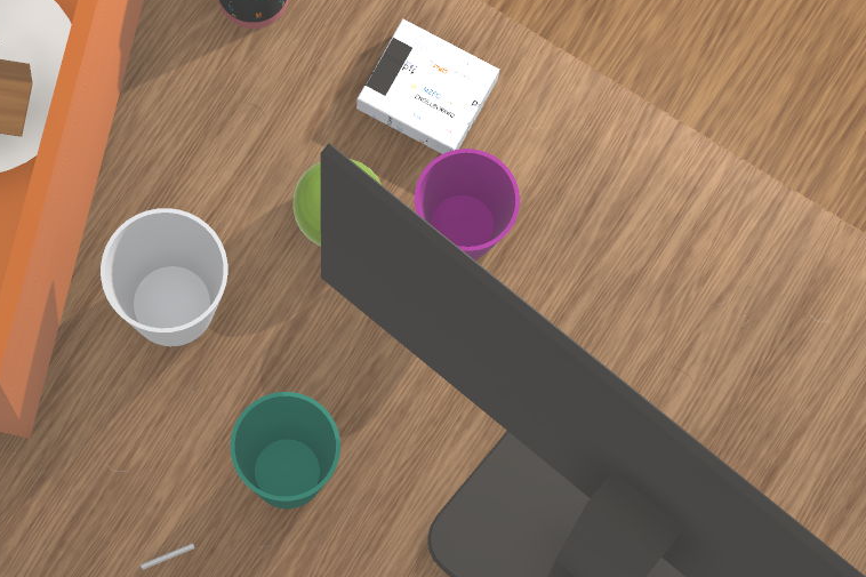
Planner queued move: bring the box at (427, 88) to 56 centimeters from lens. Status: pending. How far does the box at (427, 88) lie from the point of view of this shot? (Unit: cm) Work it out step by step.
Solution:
Actual size ≈ 7.9 cm
Opposite edges: (378, 63), (476, 114)
Size in pixels = √((476 - 378)² + (114 - 63)²) = 110 px
Focal length ≈ 3070 px
Distance from the camera = focal length · actual size / size in pixels = 3070 · 7.9 / 110 = 220.5 cm
